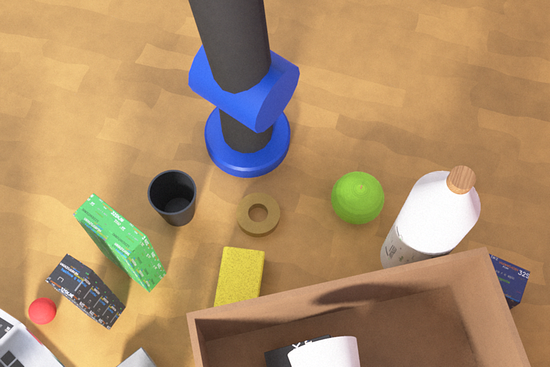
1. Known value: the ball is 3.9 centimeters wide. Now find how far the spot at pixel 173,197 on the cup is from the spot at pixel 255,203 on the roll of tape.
13.4 centimeters
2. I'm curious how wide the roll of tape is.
6.9 centimeters
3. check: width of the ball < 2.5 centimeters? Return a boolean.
false
